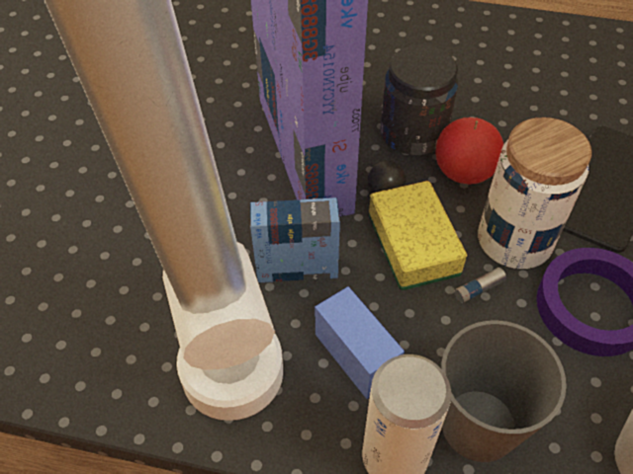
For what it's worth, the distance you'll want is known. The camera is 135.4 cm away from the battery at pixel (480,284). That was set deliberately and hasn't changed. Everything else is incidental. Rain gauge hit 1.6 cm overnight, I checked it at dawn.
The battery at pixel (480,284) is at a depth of 135.4 cm.
